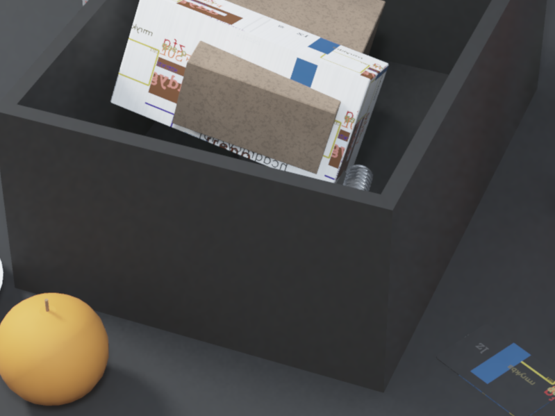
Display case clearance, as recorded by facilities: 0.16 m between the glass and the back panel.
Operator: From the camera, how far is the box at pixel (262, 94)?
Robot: 1.32 m
